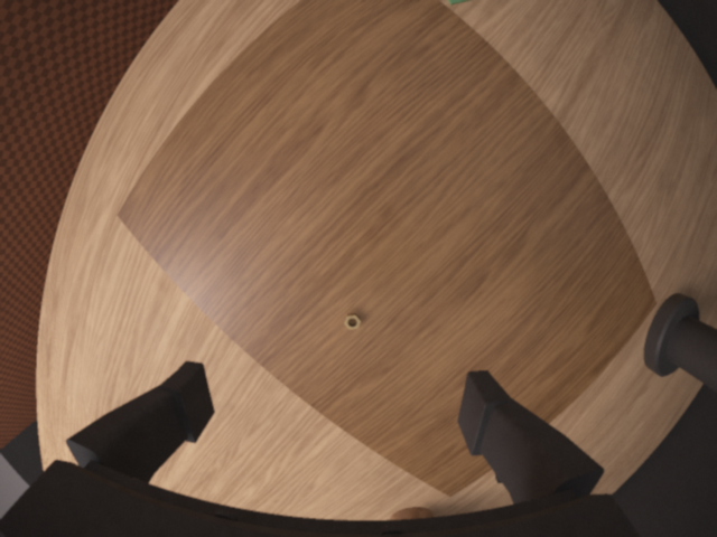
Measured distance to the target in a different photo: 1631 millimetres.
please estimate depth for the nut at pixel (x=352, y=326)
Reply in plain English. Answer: The nut at pixel (x=352, y=326) has a depth from the camera of 209 millimetres.
